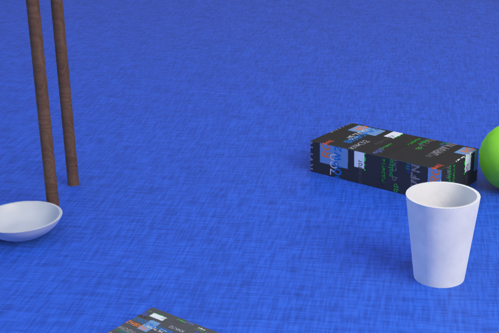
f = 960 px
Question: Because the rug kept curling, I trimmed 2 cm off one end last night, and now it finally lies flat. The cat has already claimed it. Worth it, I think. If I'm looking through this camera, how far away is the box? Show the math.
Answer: Real size ~ 20.1 cm
Edge pixels: (310, 144), (476, 178)
Size in pixels = sqrt((476 - 310)**2 + (178 - 144)**2) = 169 px
Depth = focal length * real size / size in pixels = 960 * 20.1 / 169 = 114.2 cm
